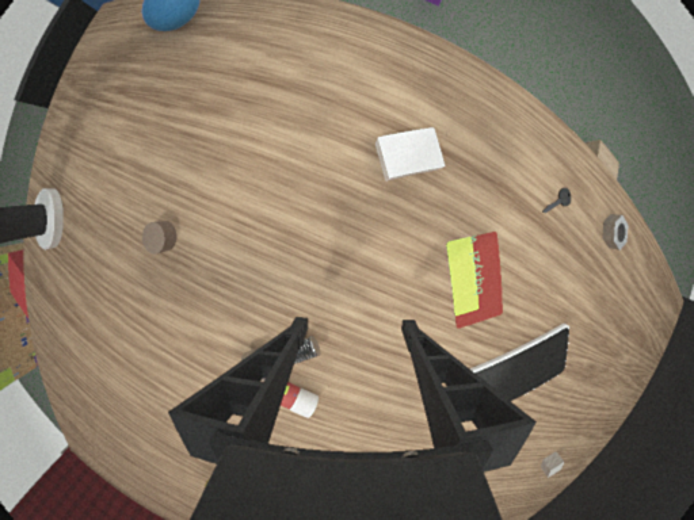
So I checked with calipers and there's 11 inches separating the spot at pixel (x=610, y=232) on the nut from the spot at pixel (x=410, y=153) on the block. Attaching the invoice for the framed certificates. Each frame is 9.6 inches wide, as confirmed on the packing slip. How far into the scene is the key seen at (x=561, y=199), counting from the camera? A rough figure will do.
8 inches.
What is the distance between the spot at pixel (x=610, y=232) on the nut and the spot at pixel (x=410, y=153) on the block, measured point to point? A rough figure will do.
11 inches.
